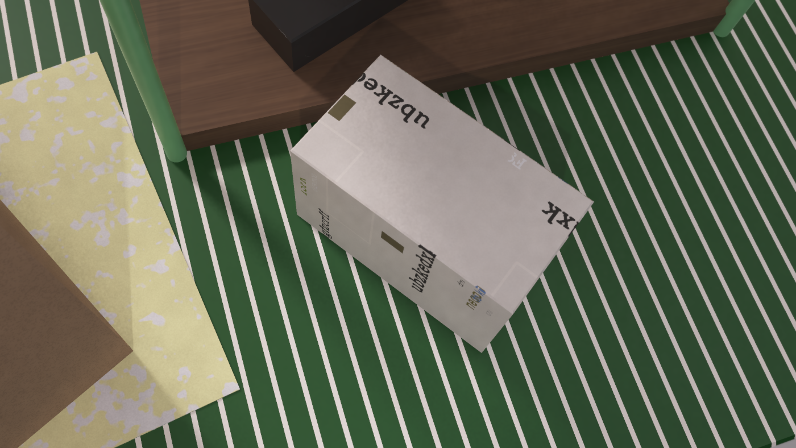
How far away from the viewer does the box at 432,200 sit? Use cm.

roughly 34 centimetres

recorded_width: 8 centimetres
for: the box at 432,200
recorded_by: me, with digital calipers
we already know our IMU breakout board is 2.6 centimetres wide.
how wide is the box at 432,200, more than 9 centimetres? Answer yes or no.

no

